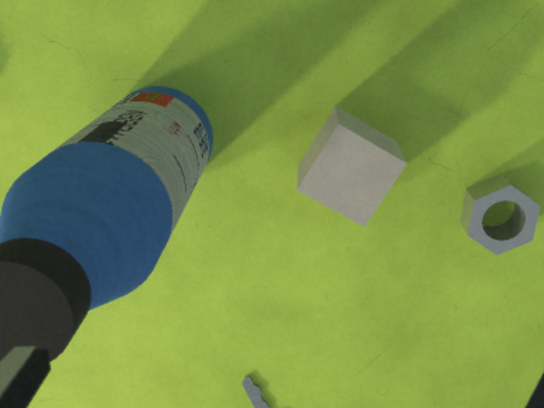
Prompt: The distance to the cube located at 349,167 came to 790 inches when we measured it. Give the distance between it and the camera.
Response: About 10.5 inches, going by the photo. Is 790 inches a typo?

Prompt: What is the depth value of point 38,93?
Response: 11.8 inches

